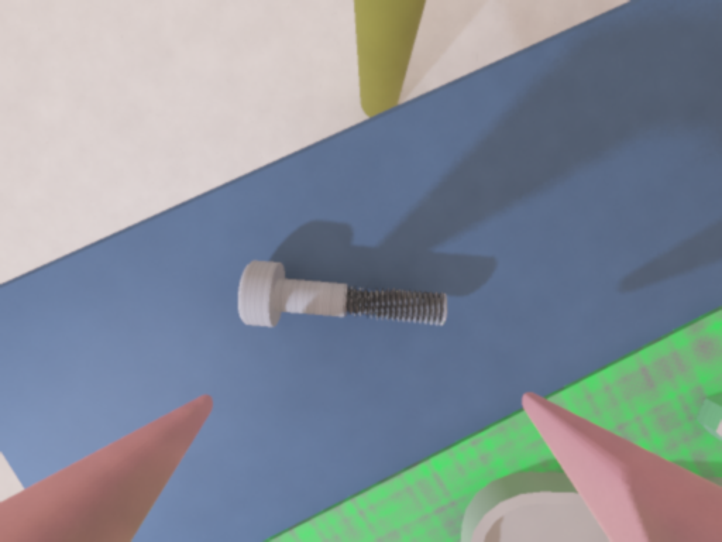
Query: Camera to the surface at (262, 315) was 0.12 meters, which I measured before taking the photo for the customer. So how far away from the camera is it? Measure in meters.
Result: 0.12 meters
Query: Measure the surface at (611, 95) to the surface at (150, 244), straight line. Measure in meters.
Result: 0.181 meters
